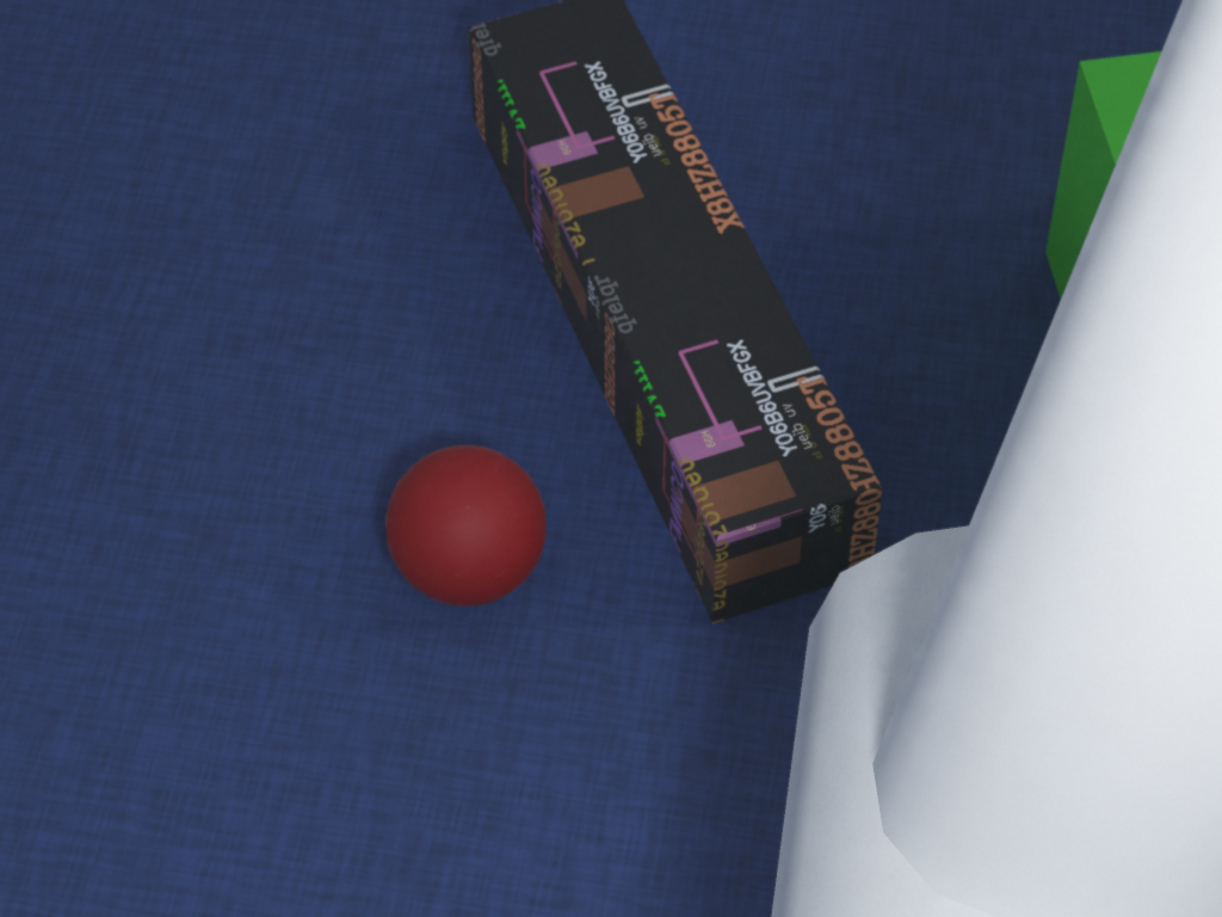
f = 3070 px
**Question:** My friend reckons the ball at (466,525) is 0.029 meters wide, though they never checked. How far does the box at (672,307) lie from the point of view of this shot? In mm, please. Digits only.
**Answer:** 777

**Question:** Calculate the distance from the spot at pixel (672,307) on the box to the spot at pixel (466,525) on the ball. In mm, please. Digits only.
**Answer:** 83

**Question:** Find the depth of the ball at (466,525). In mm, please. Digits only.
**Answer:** 740

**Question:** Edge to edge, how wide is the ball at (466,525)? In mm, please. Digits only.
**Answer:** 39

